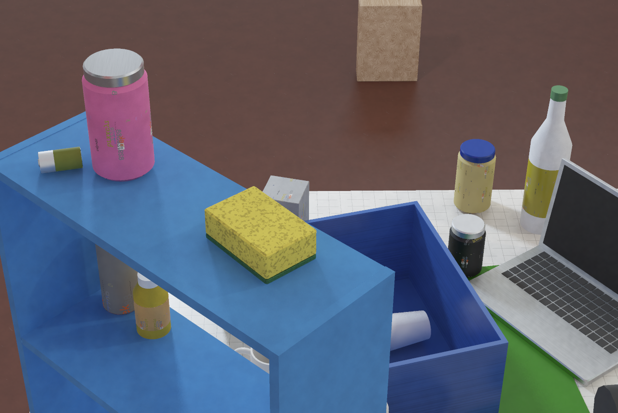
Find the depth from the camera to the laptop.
About 2.13 meters
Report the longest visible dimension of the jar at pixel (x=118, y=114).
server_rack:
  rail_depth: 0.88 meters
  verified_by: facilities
About 0.16 meters
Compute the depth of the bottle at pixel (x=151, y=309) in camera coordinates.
About 1.55 meters
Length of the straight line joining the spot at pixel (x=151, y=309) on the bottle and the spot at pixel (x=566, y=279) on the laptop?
About 0.89 meters
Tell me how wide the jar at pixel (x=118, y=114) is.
About 0.07 meters
